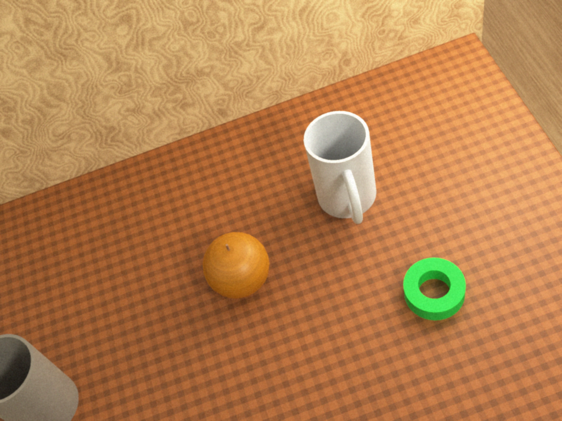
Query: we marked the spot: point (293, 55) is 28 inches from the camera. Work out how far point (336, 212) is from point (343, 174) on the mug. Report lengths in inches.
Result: 2.5 inches
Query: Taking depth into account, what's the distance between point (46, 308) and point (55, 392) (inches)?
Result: 4.4 inches
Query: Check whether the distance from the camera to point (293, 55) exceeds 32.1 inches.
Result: nope
